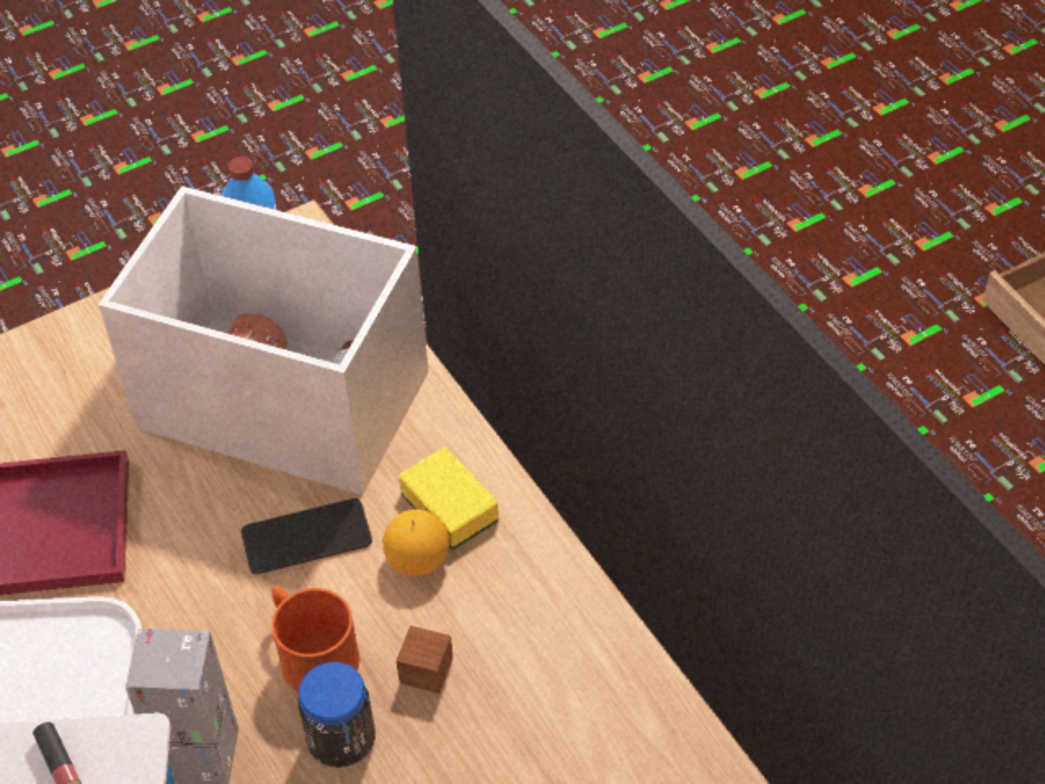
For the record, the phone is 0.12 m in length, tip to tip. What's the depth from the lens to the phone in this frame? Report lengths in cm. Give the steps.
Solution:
Actual span ≈ 12.0 cm (as stated)
Edge pixels: (244, 551), (366, 520)
Span in the image = sqrt((366 - 244)^2 + (551 - 520)^2) = 126 px
Focal length ≈ 1830 px
Depth = focal length * actual span / span in the image = 1830 * 12.0 / 126 = 174.3 cm
